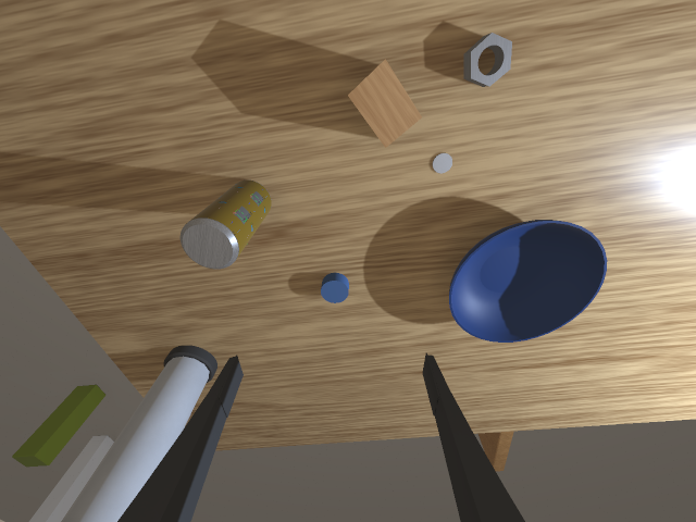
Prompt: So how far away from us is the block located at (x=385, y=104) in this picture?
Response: 26 cm

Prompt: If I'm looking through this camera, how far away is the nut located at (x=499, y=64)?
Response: 29 cm

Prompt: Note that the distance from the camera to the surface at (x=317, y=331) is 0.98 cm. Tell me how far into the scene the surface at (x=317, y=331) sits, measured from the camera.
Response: That 0.98 cm doesn't fit this picture. I'd estimate 50 cm.

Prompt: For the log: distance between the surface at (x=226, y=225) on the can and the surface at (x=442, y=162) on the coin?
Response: 26 cm

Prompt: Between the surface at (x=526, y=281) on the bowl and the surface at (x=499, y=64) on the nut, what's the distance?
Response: 30 cm

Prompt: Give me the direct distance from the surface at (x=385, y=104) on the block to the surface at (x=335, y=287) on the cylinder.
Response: 25 cm

